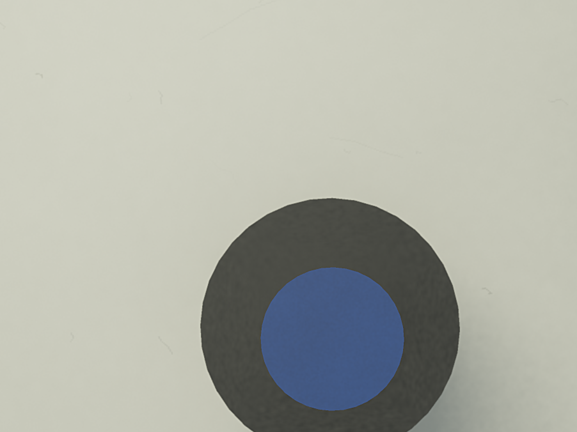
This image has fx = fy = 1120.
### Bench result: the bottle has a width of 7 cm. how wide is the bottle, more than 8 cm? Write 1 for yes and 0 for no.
0

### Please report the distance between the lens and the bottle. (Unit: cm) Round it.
25 cm

